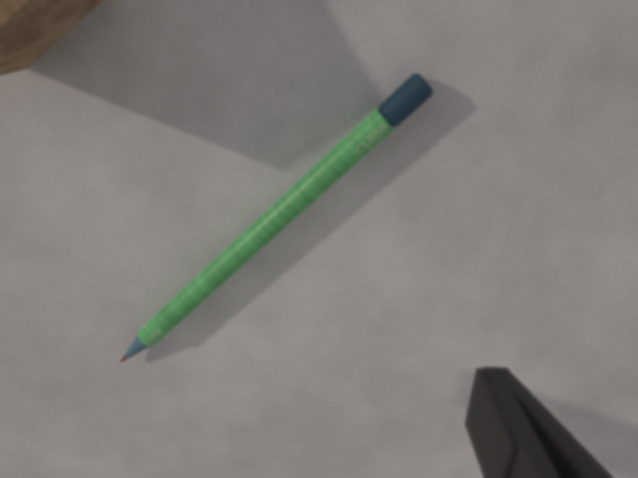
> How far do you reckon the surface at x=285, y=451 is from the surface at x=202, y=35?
About 16.3cm
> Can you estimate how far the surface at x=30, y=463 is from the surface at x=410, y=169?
About 20.5cm
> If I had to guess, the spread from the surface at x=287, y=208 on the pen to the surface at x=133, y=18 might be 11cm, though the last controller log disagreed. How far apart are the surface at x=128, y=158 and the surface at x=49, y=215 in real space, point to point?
About 3.5cm
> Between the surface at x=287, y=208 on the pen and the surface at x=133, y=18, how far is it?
About 6.4cm
